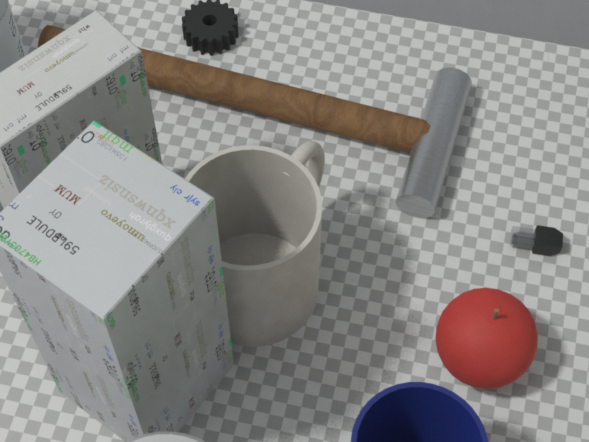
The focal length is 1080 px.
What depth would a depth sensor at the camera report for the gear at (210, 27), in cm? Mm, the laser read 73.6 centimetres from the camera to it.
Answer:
73.6 centimetres.
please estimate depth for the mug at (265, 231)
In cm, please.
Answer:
Depth: 66.4 centimetres.
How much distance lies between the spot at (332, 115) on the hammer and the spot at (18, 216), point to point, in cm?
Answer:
It comes to 27.6 centimetres.
